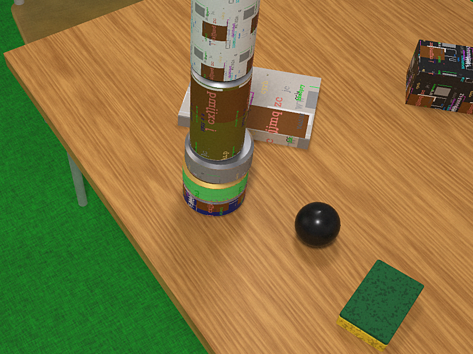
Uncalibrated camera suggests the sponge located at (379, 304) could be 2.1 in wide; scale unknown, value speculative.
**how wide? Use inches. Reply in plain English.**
The width of the sponge located at (379, 304) is 2.4 in.

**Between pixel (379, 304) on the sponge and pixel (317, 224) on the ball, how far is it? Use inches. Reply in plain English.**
Measured in 3D, the distance from pixel (317, 224) on the ball to pixel (379, 304) on the sponge is 4.7 in.

